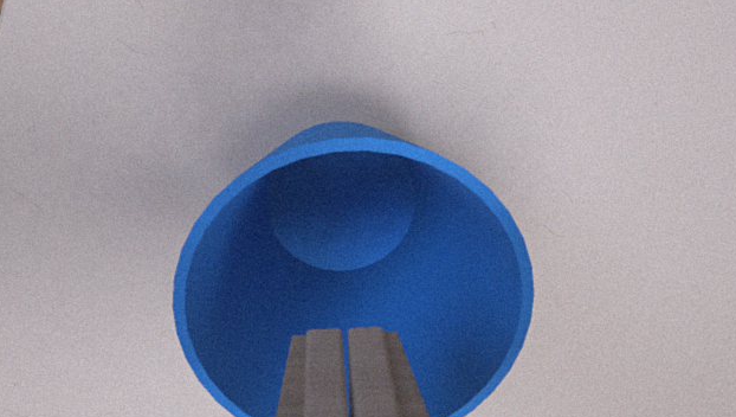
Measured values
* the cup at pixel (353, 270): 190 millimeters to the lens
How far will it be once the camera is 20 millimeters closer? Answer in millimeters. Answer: That would be 170 millimeters.
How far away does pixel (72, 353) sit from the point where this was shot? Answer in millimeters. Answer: Depth: 197 millimeters.
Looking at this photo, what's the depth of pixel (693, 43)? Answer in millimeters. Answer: The camera is 176 millimeters from pixel (693, 43).
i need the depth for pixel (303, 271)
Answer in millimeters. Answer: The depth is 183 millimeters.
